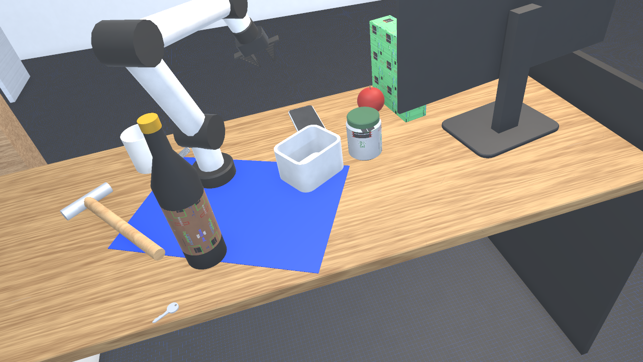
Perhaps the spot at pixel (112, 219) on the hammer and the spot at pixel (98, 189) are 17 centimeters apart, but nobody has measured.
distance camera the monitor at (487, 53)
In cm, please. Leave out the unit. 86.6
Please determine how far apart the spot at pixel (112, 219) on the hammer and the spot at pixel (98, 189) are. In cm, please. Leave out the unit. 12.7
